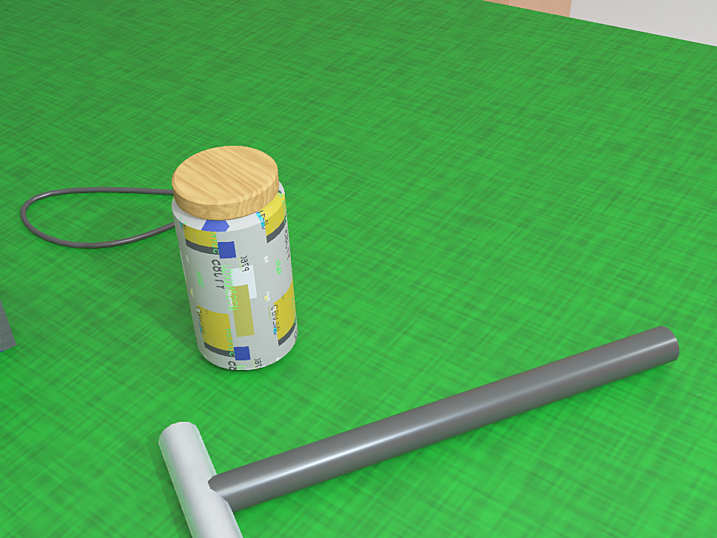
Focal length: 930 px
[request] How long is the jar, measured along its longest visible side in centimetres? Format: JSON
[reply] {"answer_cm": 15.3}
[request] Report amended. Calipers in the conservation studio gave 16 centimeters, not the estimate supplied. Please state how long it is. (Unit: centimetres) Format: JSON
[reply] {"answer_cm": 16}
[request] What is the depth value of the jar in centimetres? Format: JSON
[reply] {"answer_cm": 60.8}
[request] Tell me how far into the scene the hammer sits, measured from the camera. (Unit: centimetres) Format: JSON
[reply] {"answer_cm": 58.4}
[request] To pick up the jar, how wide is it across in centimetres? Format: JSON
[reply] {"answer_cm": 7.4}
